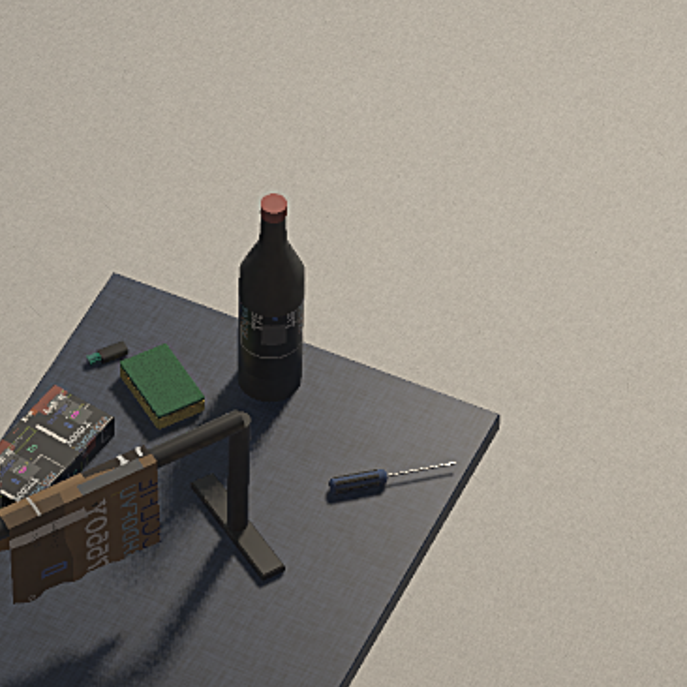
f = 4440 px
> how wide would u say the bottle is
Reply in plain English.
The physical width of the bottle comes out to 0.07 m.
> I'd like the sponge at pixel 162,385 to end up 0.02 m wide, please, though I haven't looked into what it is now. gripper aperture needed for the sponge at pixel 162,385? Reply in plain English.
The sponge at pixel 162,385 has a width of 0.07 m.
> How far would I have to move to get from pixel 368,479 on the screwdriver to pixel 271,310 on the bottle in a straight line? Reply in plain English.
Straight-line distance, pixel 368,479 on the screwdriver to pixel 271,310 on the bottle: 0.23 m.
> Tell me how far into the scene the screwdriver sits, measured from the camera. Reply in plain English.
The z-distance from the camera to the screwdriver is 5.1 m.
